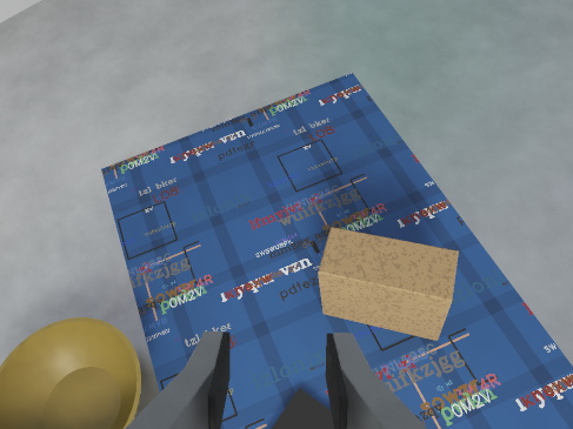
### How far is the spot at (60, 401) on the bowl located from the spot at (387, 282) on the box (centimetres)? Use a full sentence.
In the real scene, the spot at (60, 401) on the bowl and the spot at (387, 282) on the box are separated by 24.6 centimetres, point to point.

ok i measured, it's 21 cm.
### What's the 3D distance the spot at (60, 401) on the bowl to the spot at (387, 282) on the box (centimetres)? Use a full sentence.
A straight line from the spot at (60, 401) on the bowl to the spot at (387, 282) on the box would be 21 centimetres long.

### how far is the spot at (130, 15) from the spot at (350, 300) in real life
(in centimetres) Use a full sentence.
As the crow flies, the spot at (350, 300) to the spot at (130, 15) is 39.2 centimetres.

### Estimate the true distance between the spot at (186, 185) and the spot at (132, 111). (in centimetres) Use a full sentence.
The direct distance between the spot at (186, 185) and the spot at (132, 111) works out to 10.4 centimetres.

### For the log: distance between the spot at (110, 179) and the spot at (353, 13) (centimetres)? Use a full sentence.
The direct distance between the spot at (110, 179) and the spot at (353, 13) works out to 27 centimetres.

